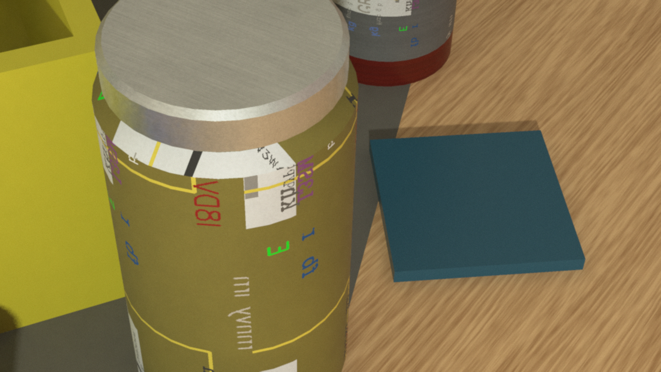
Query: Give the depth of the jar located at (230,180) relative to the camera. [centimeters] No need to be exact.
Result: Roughly 31 cm
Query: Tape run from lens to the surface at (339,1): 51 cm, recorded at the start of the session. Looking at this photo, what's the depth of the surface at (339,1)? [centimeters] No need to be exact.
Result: 51 cm
